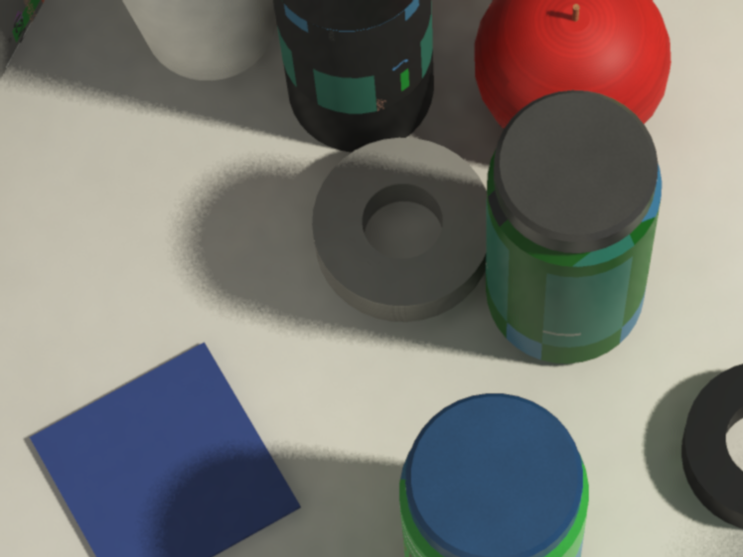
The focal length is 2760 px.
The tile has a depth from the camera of 42.3 inches.
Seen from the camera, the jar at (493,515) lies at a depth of 37.6 inches.
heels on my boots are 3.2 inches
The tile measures 3.1 inches across.
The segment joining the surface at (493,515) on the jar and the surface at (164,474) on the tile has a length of 6.9 inches.
